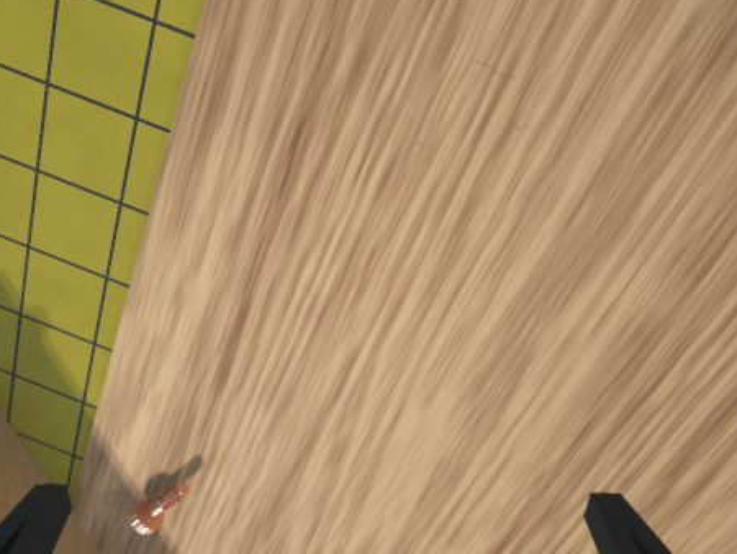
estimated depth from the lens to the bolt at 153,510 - 19 centimetres
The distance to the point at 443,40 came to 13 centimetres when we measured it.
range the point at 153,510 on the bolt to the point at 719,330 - 15 centimetres
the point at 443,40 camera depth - 13 centimetres
